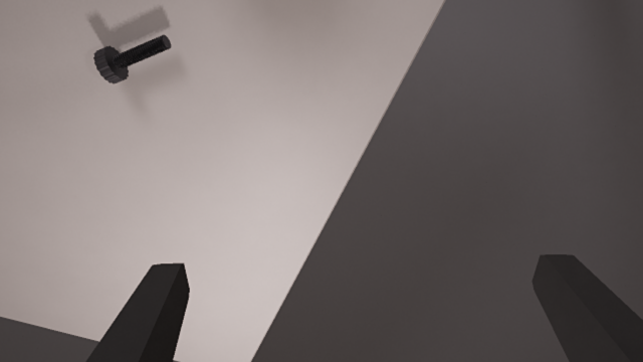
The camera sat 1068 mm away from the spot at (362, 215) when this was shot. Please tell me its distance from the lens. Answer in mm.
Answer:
The depth is 1068 millimetres.
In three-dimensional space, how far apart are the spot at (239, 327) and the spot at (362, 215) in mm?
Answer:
651 millimetres
